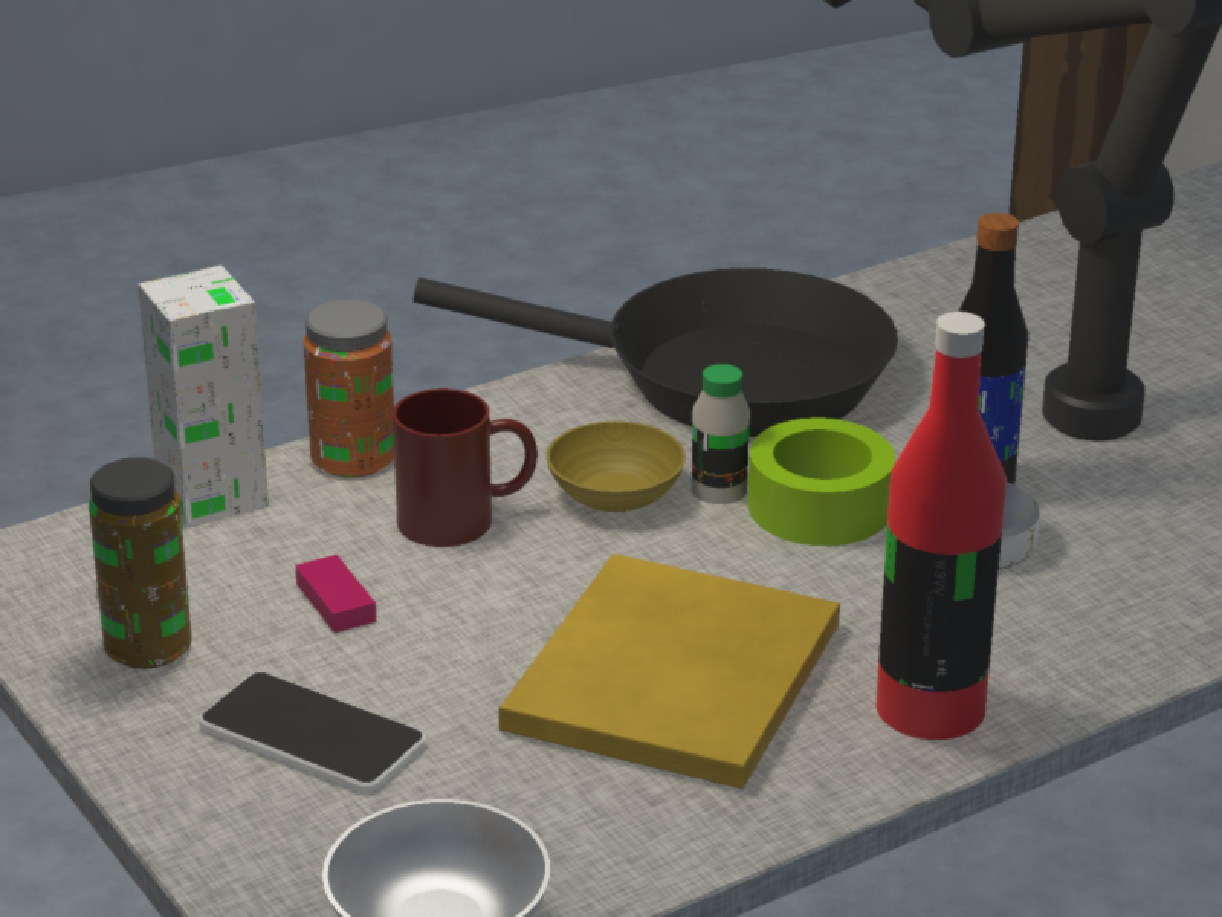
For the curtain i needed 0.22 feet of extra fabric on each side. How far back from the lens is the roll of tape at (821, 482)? approximately 7 feet
